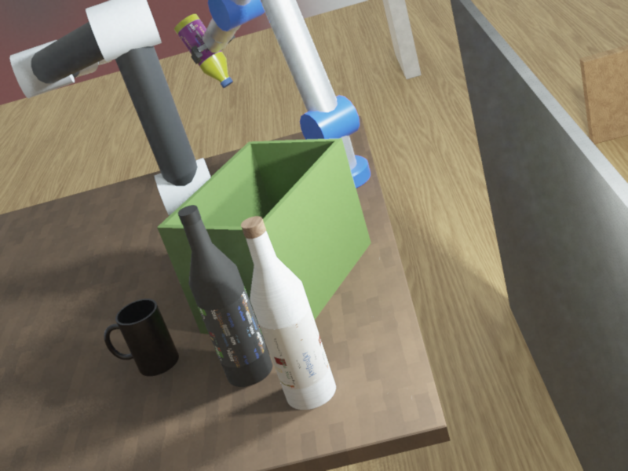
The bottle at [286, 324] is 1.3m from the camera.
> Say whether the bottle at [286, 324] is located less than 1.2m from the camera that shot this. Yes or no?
no
